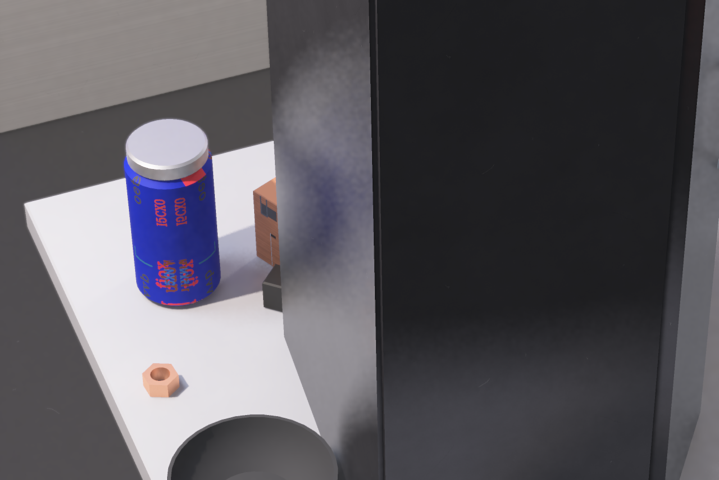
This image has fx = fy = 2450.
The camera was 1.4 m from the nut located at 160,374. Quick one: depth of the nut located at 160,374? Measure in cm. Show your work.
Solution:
Distance from the camera ≈ 140.0 cm (from the question)
No estimate is needed, so the answer is 140.0 cm.
